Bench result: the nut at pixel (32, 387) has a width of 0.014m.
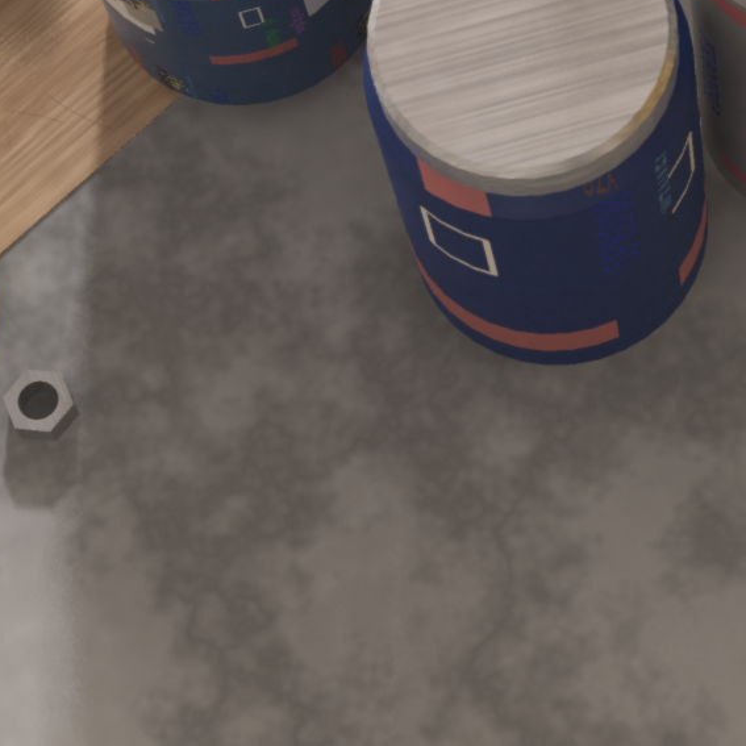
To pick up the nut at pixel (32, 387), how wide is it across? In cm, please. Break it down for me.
Physical span: about 1.4 cm, as given
There's nothing to calculate: the width is 1.4 cm.
